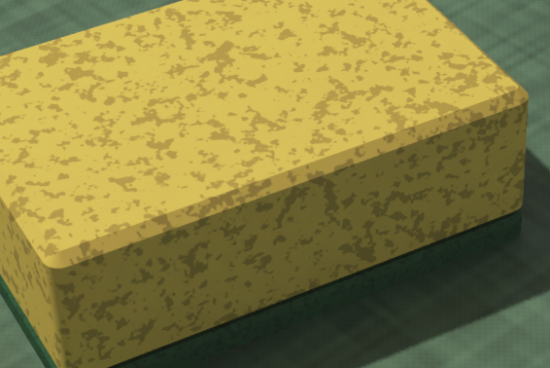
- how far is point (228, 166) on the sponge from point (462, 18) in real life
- about 114 mm
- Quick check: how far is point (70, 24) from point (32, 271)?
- about 116 mm
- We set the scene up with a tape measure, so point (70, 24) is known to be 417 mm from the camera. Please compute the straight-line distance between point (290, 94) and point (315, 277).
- about 34 mm
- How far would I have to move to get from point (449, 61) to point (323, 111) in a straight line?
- about 28 mm
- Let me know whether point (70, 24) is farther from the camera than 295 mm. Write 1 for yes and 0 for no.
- 1
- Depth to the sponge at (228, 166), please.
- about 317 mm
